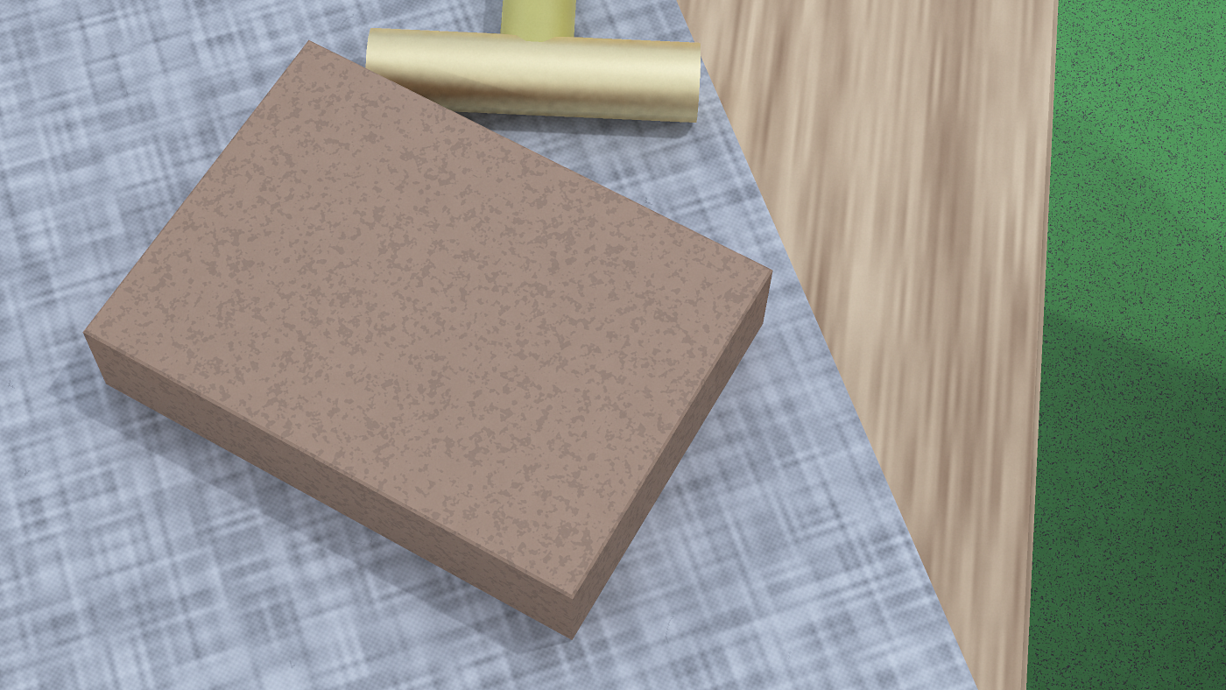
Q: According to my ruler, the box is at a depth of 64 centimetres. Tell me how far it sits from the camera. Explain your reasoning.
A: Depth = 64.0 cm (your figure)
No estimate is needed, so the answer is 64.0 cm.
